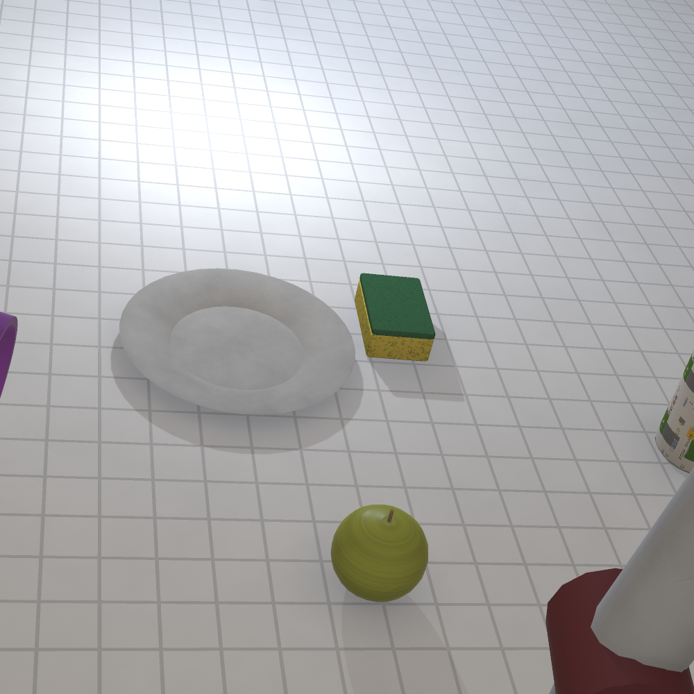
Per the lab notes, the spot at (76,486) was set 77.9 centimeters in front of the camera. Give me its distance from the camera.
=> 77.9 centimeters.
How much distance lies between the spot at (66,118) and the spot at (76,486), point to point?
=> ~48.1 centimeters.
